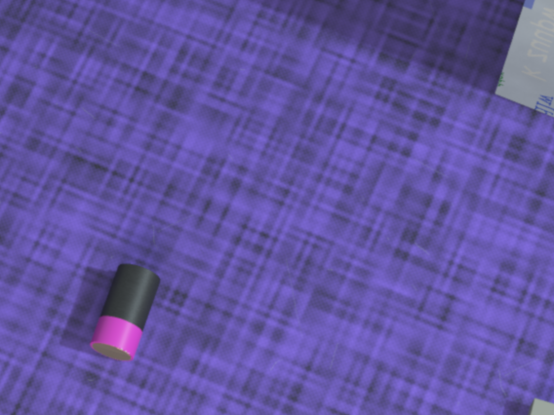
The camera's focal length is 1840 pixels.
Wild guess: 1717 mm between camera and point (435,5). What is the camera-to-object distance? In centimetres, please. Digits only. 114.6
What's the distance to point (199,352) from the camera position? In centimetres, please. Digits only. 105.5
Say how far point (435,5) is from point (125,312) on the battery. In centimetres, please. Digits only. 28.3
